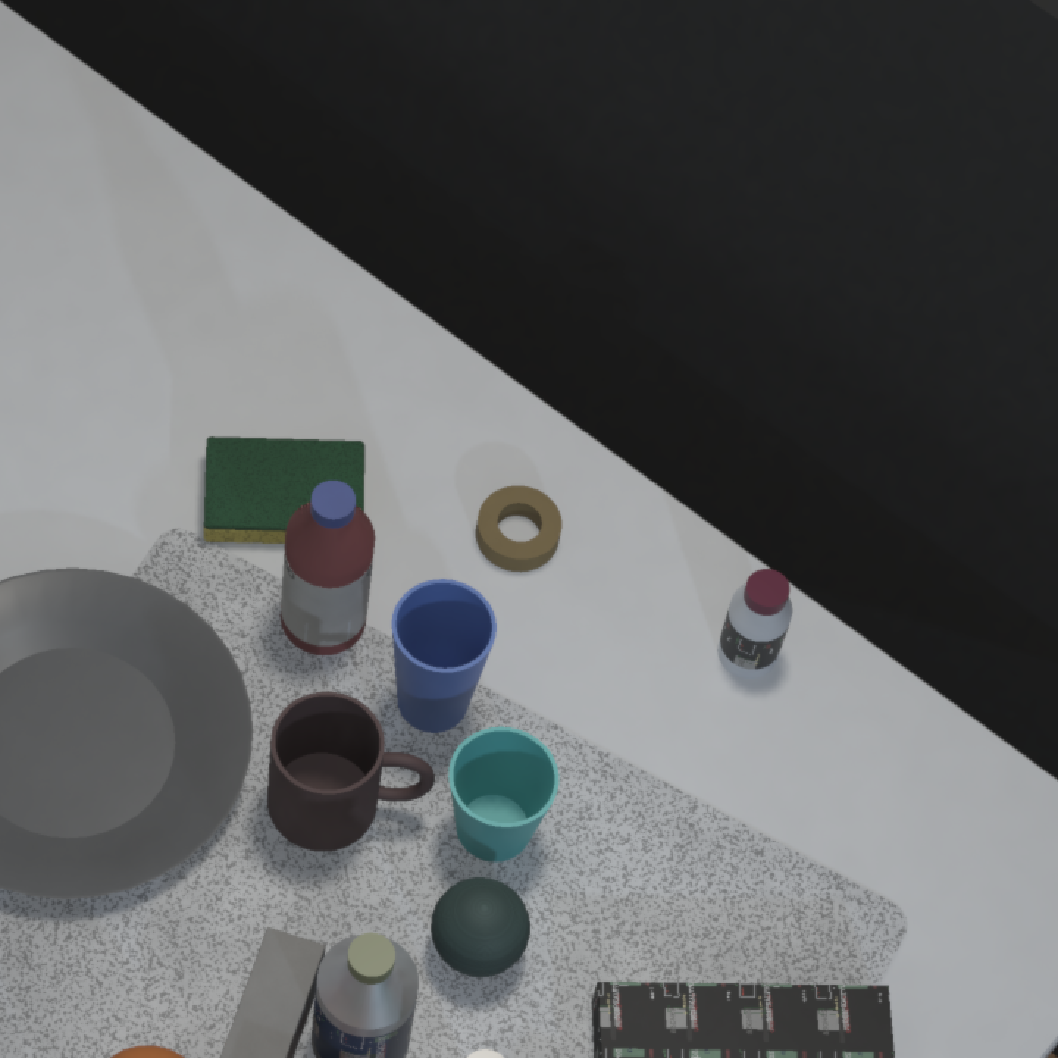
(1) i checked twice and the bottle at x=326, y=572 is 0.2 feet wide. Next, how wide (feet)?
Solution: 0.2 feet
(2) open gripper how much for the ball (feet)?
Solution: 0.2 feet
